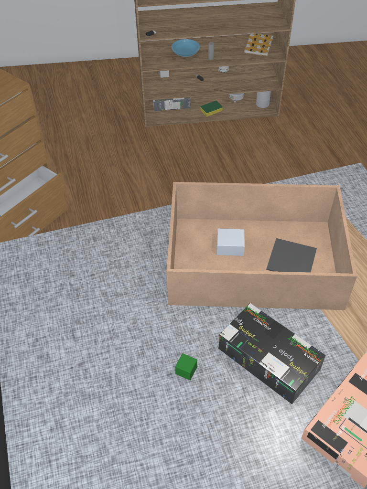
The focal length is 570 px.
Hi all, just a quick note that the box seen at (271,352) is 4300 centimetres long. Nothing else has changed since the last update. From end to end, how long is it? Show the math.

4300 centimetres can't be right, so I'll go by the picture.
Distance from the camera: about 112.2 cm
Edge pixels: (232, 321), (310, 381)
Apparent size = sqrt((310 - 232)^2 + (381 - 321)^2) = 98 px
Physical size = distance from the camera * apparent size / focal length = 112.2 * 98 / 570 = 19.3 cm
